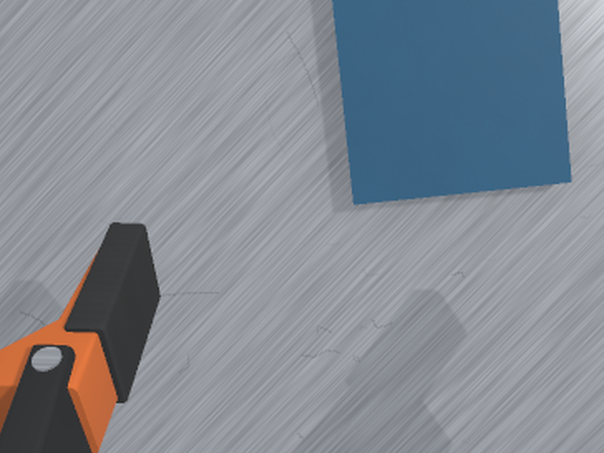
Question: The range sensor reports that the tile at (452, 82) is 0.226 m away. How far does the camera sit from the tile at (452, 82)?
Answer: 0.226 m

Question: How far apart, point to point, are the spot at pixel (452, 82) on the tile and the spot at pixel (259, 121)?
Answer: 0.071 m

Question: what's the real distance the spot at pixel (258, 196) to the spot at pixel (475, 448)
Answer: 0.127 m

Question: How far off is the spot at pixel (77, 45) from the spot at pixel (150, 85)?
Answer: 0.029 m

